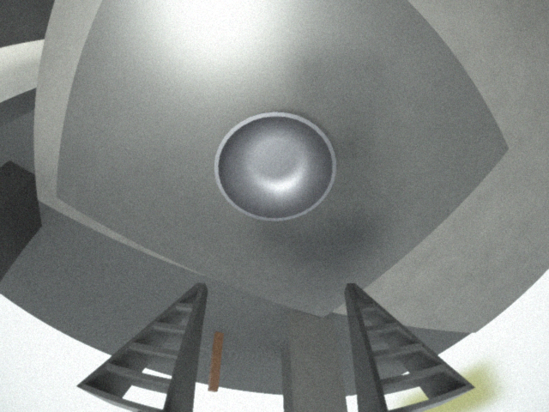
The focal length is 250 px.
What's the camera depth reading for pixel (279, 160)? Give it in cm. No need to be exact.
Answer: 22 cm
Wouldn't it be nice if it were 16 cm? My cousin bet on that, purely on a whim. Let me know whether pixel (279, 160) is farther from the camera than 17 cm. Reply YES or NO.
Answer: YES
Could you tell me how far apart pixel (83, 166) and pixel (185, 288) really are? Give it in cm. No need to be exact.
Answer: 179 cm
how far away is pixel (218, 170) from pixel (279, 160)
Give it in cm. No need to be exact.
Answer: 6 cm
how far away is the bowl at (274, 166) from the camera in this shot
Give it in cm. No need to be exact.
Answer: 22 cm
